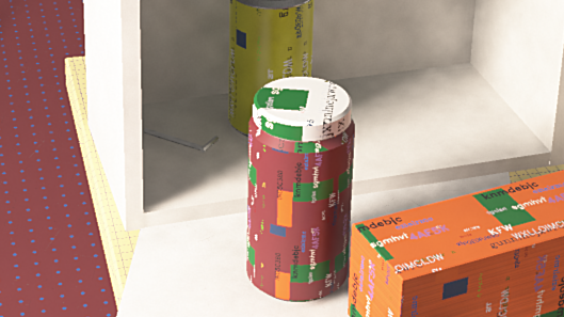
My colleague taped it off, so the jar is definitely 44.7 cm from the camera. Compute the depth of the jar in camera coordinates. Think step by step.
Distance = 44.7 cm (from the question)
So the depth is 44.7 cm.
